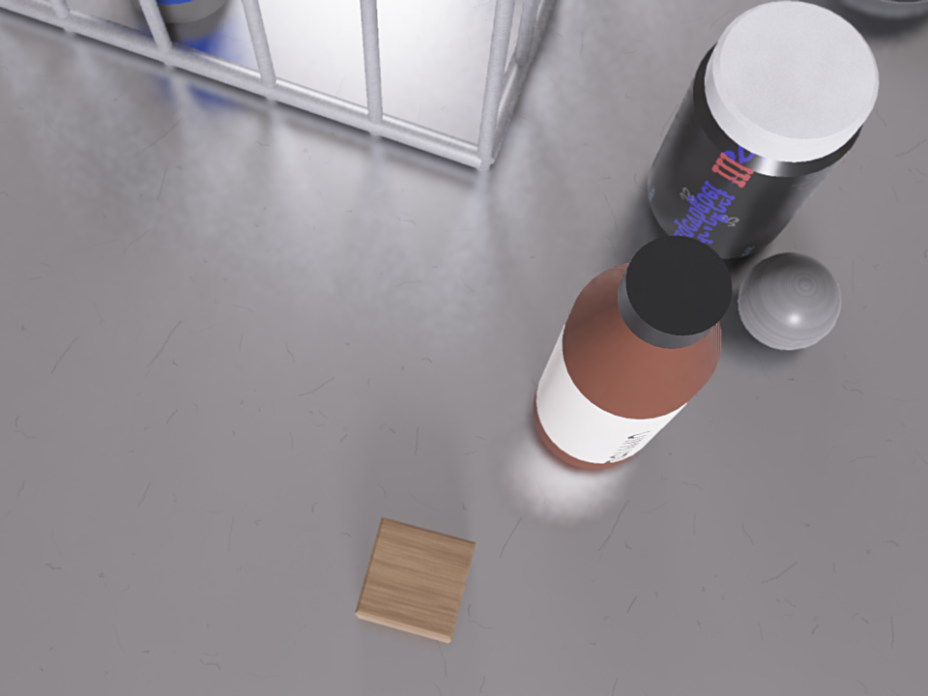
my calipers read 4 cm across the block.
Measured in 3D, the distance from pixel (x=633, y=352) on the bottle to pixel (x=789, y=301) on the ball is 15 cm.
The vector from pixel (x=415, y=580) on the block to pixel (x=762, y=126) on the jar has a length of 22 cm.
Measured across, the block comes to 4 cm.
